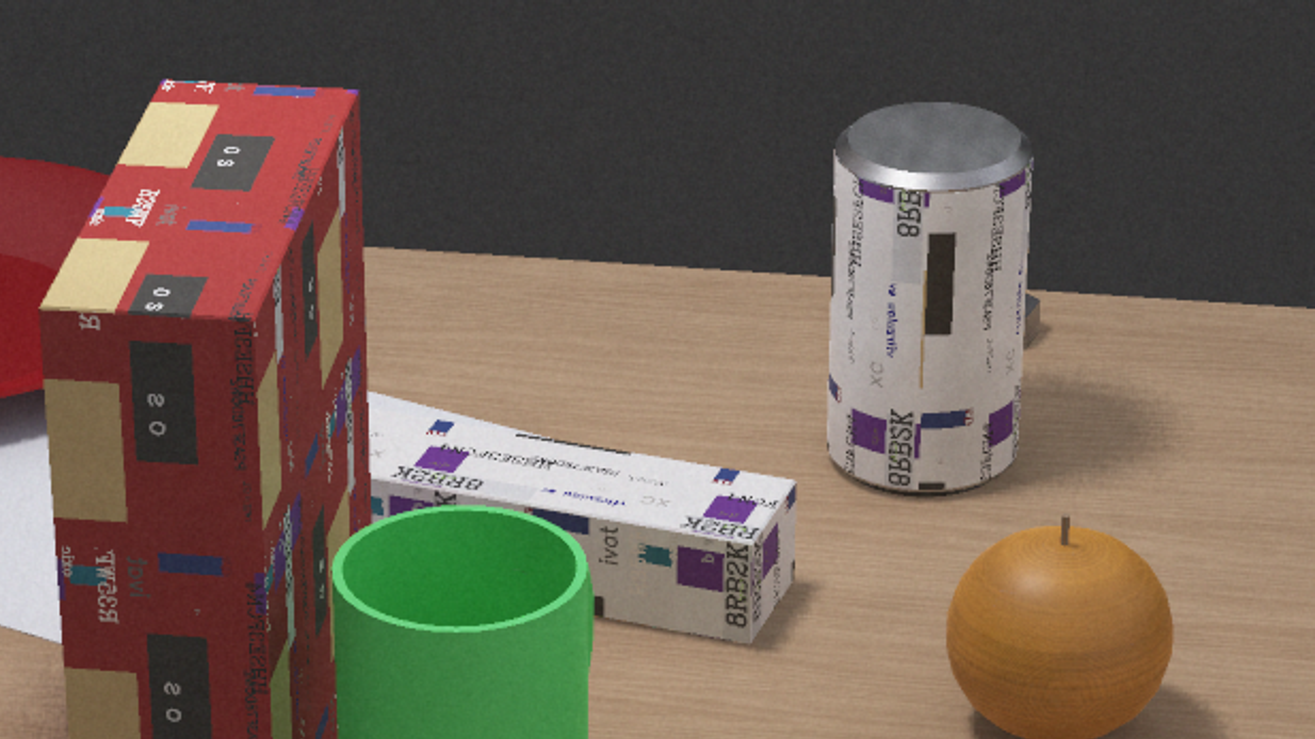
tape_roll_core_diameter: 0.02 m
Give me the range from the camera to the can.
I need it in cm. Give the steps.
Physical span ≈ 13.3 cm
Edges: (924, 495), (935, 104)
Apparent span = √((935 - 924)² + (495 - 104)²) = 391 px
Focal length ≈ 4770 px
Distance from the camera = focal length · physical span / apparent span = 4770 · 13.3 / 391 = 162.3 cm
